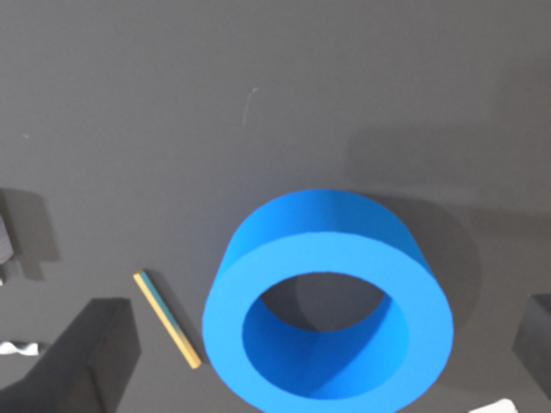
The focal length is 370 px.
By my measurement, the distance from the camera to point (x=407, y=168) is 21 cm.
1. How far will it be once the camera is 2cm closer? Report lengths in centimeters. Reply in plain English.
That would be 19cm.
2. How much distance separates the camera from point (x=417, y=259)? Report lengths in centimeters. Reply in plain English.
Seen from the camera, point (x=417, y=259) lies at a depth of 17.5cm.
